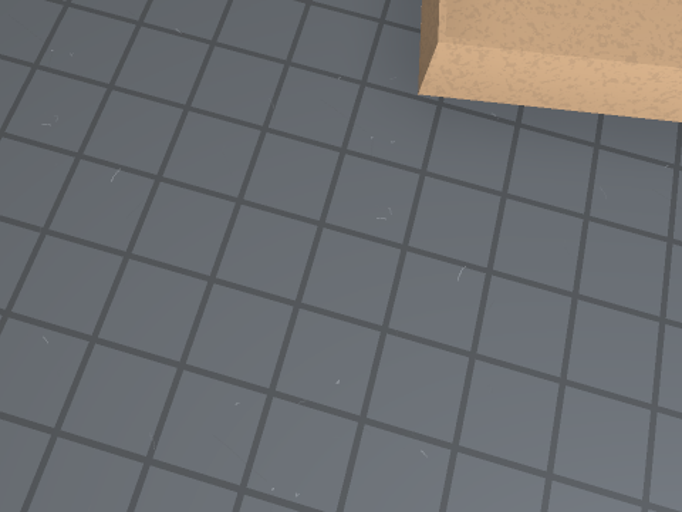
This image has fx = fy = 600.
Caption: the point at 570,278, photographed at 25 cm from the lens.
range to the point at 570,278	25 cm
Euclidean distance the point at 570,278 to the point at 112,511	19.5 cm
